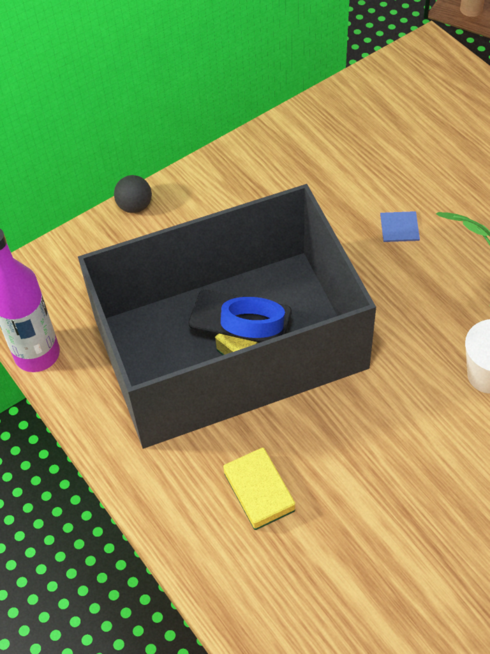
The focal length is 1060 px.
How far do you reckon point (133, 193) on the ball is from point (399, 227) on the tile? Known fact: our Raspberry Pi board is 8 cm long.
About 47 cm.
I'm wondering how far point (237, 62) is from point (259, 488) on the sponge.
Approximately 110 cm.
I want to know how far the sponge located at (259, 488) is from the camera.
Approximately 154 cm.
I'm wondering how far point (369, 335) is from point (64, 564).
I'd say 113 cm.
